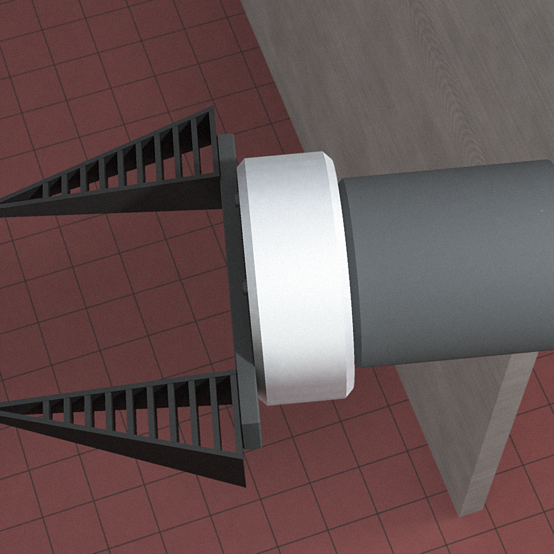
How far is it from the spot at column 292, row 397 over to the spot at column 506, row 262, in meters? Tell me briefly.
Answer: Estimated: 0.079 metres.
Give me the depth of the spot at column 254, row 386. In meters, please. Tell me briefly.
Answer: Looks like 0.485 metres.
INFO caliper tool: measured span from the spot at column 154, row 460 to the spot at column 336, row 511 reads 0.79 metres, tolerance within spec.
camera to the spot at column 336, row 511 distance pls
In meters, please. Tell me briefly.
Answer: Depth: 1.261 metres.
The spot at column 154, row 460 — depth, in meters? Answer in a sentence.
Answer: It's 0.486 metres away.
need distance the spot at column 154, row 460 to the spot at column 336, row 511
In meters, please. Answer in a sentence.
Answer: The stated value is 0.79 metres.
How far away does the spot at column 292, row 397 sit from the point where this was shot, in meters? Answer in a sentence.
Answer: The depth is 0.503 metres.
